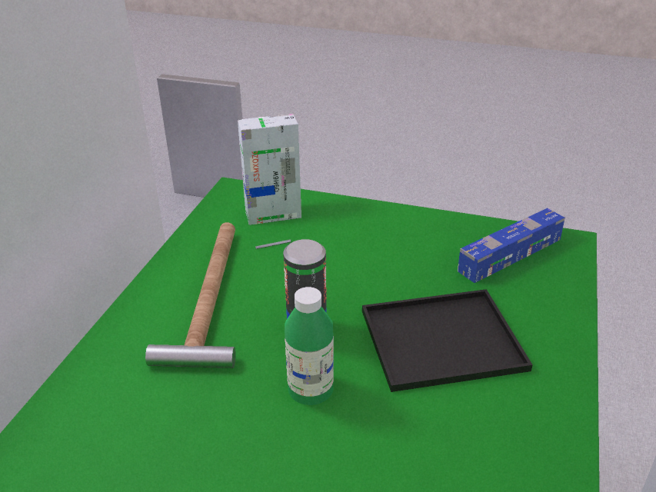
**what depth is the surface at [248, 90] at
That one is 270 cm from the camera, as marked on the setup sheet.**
270 cm

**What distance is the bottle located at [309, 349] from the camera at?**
57.4 cm

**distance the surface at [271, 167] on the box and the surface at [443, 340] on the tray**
28.6 cm

